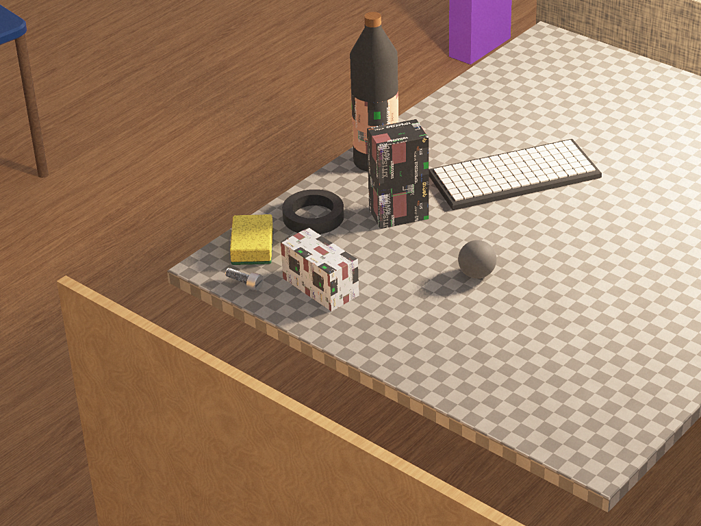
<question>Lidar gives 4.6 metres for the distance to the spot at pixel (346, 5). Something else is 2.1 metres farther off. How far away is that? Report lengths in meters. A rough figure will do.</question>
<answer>6.7</answer>
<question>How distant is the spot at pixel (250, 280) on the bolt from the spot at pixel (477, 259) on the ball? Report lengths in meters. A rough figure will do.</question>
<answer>0.3</answer>
